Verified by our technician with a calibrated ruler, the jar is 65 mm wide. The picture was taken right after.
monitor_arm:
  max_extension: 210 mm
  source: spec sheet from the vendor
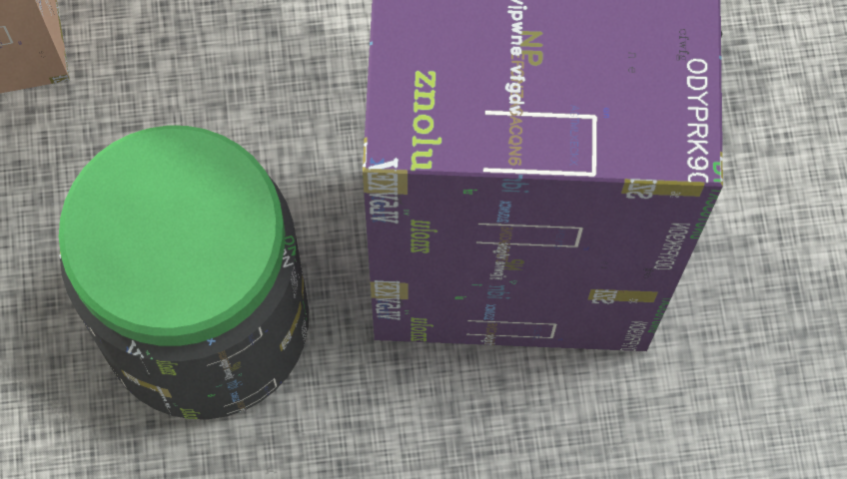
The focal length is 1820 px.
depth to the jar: 496 mm.
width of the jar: 65 mm.
